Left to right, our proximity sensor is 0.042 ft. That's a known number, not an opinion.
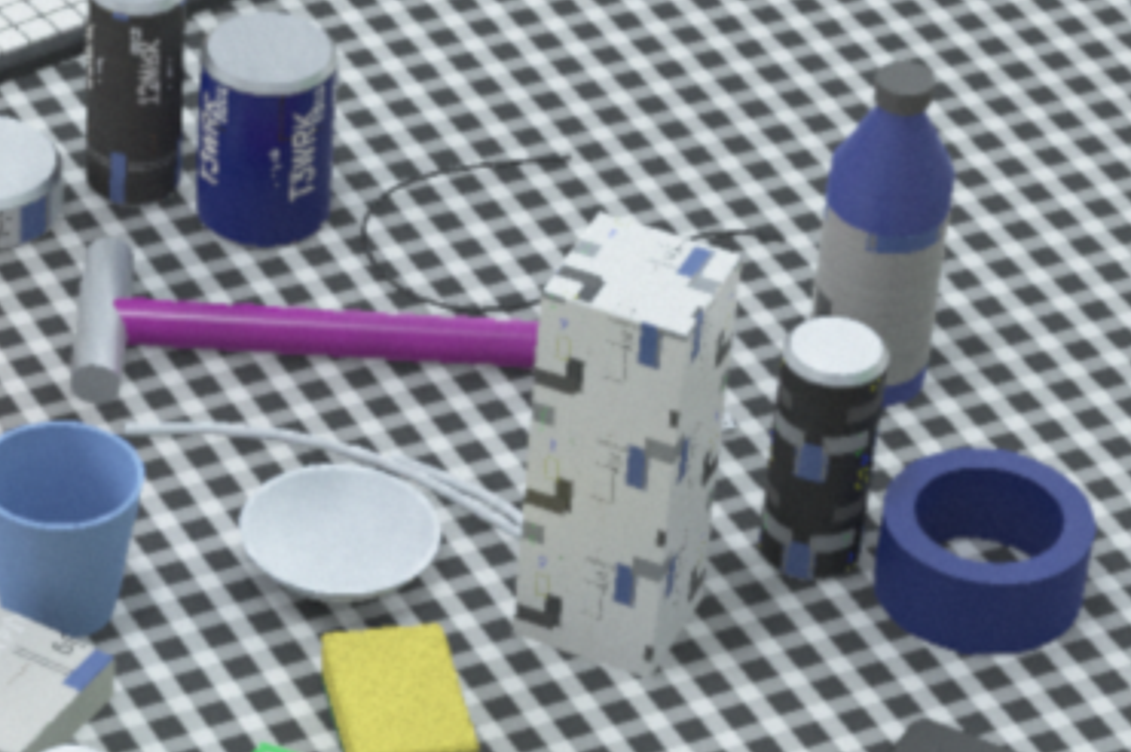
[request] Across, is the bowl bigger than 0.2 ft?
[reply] Yes.
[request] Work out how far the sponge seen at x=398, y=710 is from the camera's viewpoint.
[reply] The camera is 8.6 ft from the sponge seen at x=398, y=710.
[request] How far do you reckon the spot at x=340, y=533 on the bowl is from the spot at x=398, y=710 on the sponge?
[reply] Roughly 0.5 ft.
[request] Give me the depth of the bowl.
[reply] Approximately 9 ft.
